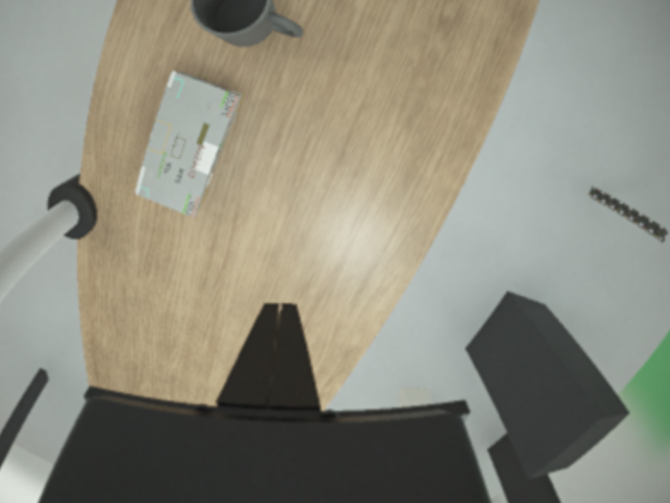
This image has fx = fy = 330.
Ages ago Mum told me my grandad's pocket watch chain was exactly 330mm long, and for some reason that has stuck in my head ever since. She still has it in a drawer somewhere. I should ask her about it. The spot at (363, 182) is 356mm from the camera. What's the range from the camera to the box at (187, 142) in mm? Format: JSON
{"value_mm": 284}
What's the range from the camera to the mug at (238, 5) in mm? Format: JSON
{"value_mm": 249}
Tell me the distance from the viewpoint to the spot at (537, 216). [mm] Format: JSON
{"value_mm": 1165}
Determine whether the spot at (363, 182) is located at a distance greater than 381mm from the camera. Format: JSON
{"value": false}
